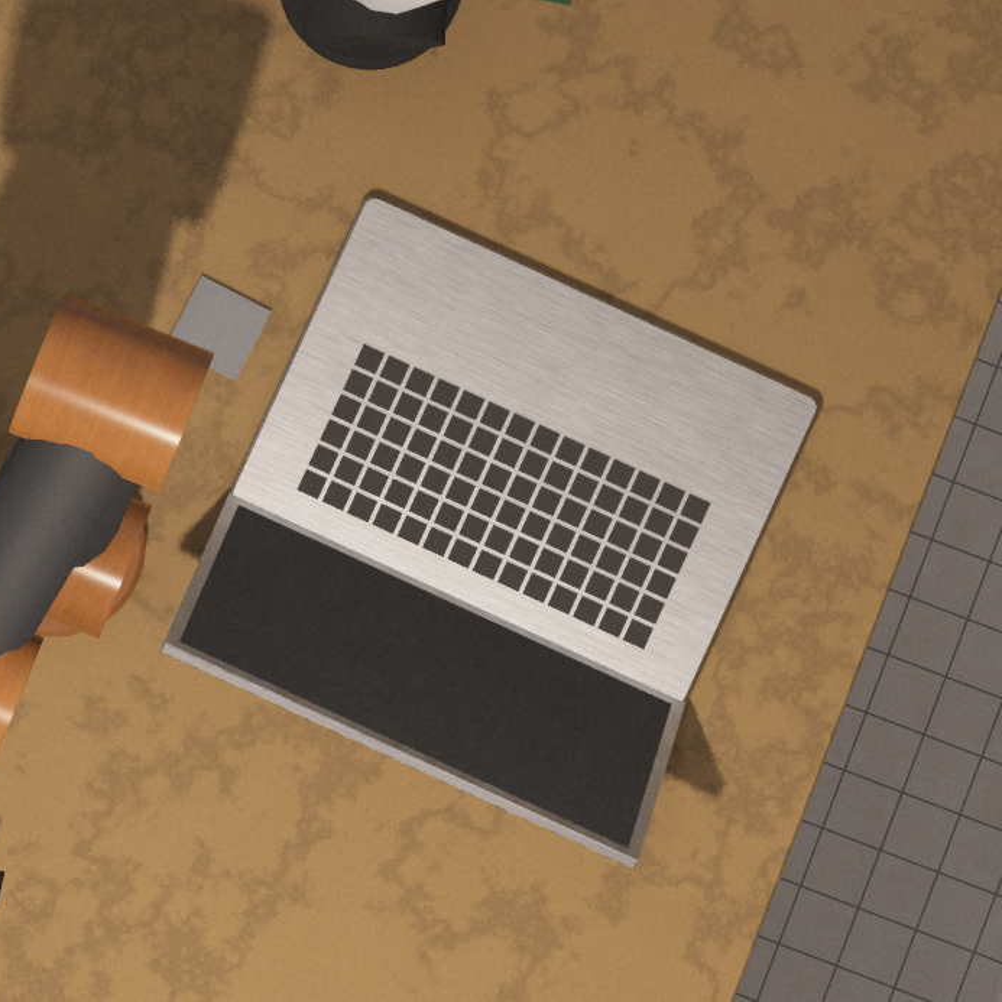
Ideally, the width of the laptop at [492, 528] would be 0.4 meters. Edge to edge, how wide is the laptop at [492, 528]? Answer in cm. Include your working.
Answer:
Distance from the camera ~ 478.1 cm
Edge pixels: (262, 420), (718, 630)
Apparent size = sqrt((718 - 262)**2 + (630 - 420)**2) = 502 px
Focal length ~ 6940 px
Physical size = distance from the camera * apparent size / focal length = 478.1 * 502 / 6940 = 34.6 cm
